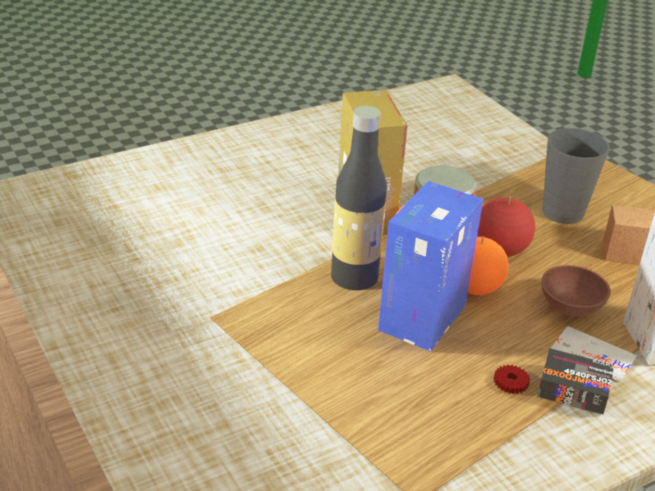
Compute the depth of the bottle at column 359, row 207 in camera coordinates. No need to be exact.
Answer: Roughly 114 cm
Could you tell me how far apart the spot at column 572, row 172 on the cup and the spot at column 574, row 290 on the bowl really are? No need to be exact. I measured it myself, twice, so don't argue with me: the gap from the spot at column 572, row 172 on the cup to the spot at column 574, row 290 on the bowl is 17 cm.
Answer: 17 cm
